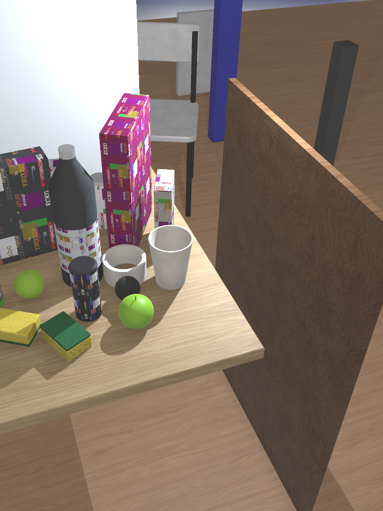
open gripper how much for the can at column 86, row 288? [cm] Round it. Around 5cm across.
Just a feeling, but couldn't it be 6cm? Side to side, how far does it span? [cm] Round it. Just about 5cm.
